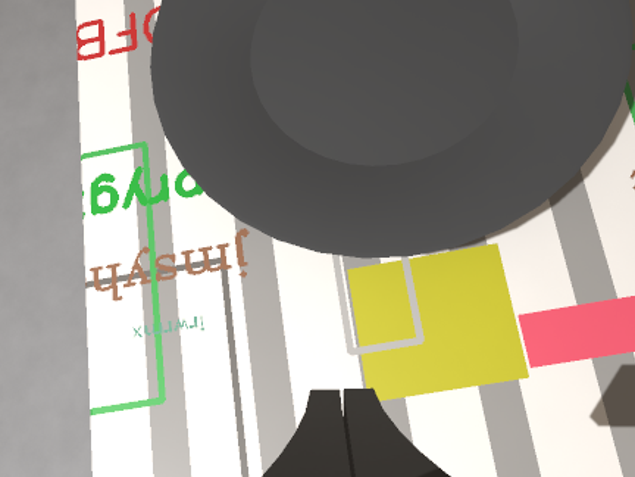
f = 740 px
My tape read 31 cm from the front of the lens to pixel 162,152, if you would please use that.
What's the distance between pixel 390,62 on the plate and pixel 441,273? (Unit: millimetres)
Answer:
91 mm
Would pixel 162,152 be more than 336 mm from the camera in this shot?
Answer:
No
